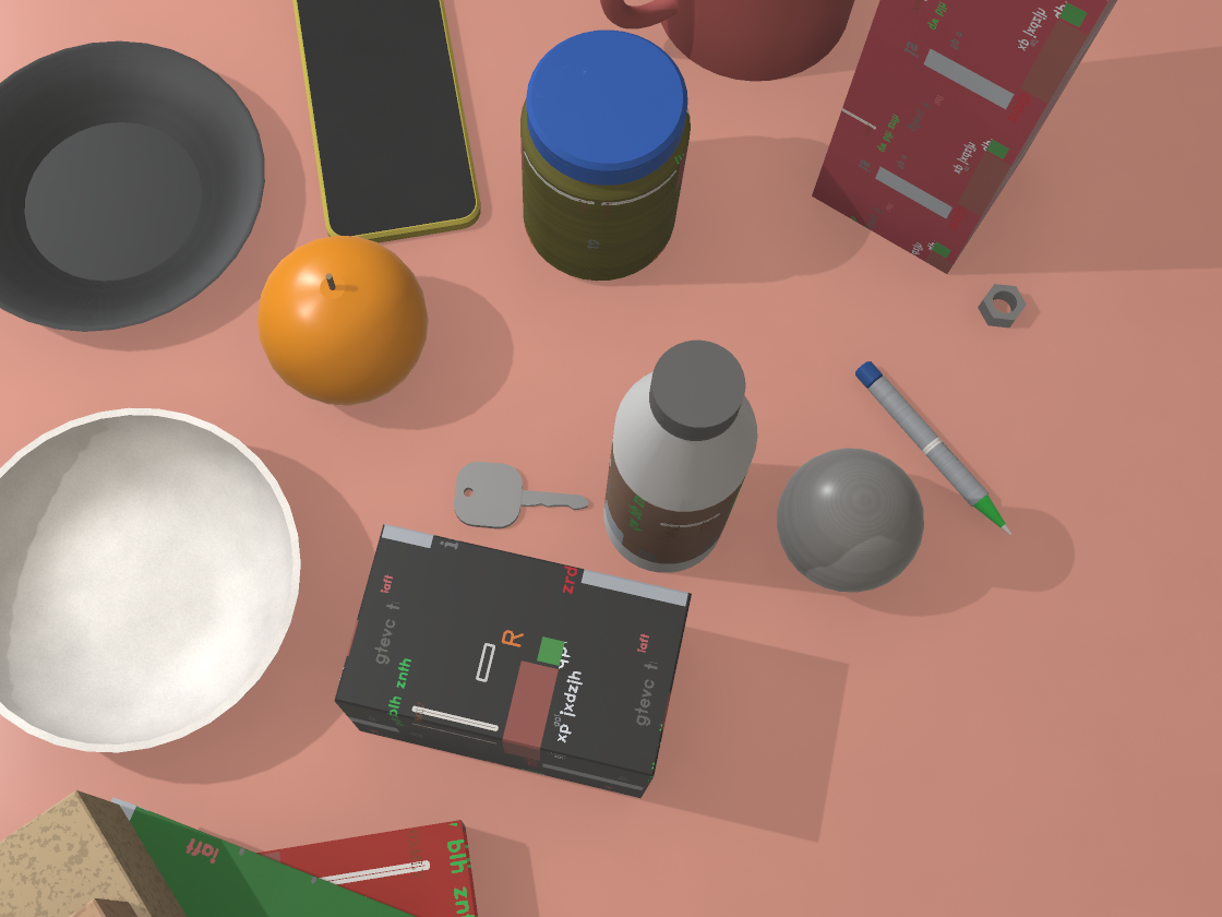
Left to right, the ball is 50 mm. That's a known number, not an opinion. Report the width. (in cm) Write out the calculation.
Real size ≈ 5.0 cm (as stated)
There's nothing to calculate: the width is 5.0 cm.
